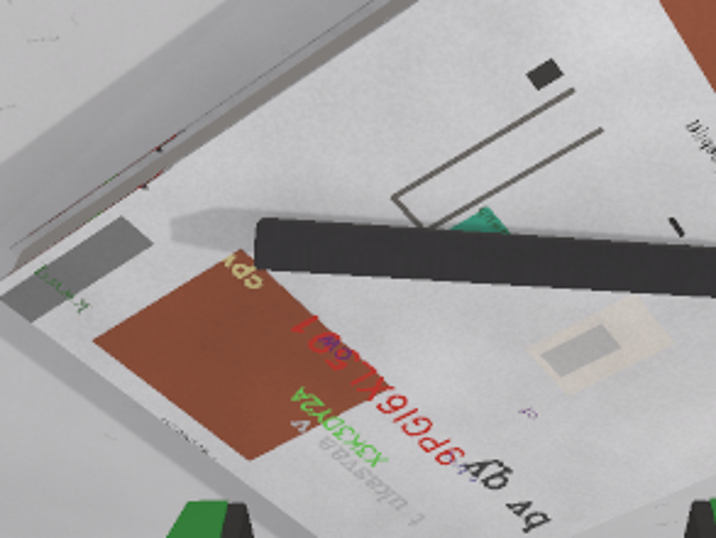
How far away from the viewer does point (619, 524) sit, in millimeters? Roughly 236 millimetres.
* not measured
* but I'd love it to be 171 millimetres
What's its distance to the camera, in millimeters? Roughly 236 millimetres.
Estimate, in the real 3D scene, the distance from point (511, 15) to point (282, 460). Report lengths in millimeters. Roughly 107 millimetres.
